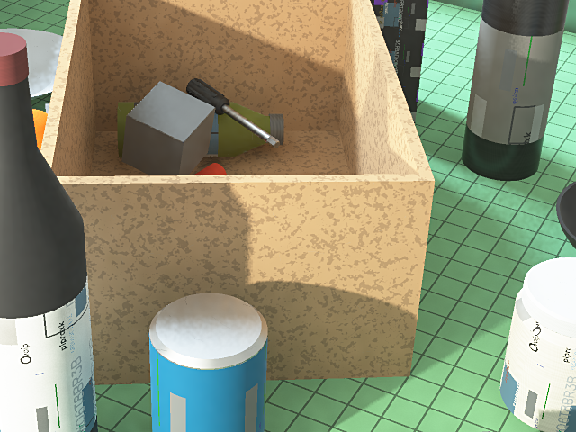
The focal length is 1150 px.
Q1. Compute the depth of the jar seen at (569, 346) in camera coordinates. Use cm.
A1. 75.4 cm

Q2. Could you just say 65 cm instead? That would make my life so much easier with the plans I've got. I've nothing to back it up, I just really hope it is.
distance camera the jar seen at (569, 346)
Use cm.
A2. 75.4 cm

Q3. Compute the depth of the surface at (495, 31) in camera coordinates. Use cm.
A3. 102.3 cm

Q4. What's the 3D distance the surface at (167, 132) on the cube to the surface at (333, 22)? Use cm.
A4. 21.7 cm

